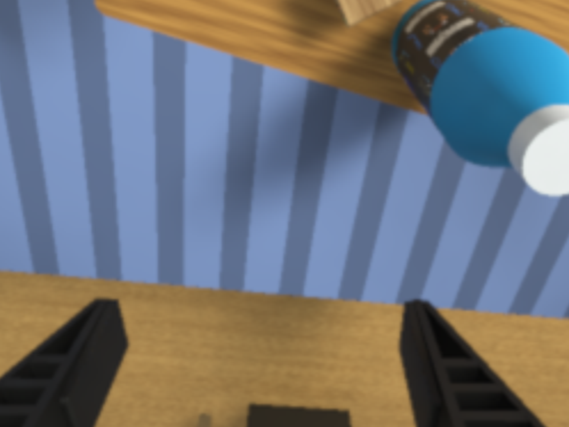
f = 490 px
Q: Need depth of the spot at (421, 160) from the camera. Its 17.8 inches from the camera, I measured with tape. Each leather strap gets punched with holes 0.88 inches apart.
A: 17.8 inches.
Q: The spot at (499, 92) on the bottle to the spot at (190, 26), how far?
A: ~10 inches.
